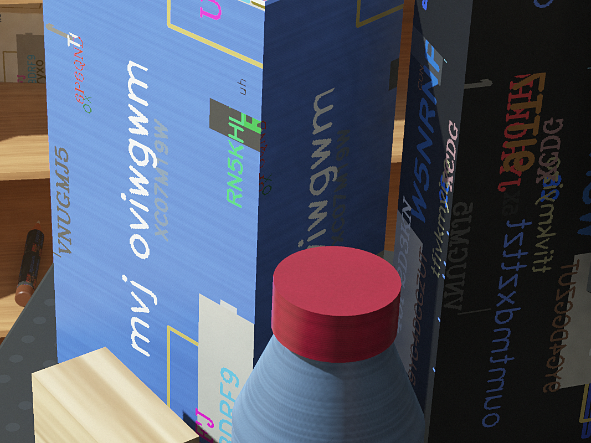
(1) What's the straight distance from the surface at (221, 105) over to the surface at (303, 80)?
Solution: roughly 1 inch
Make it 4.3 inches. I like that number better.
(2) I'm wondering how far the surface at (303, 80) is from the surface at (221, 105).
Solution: roughly 1 inch
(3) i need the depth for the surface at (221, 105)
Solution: roughly 18.4 inches
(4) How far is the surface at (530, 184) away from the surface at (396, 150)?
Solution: roughly 42.2 inches
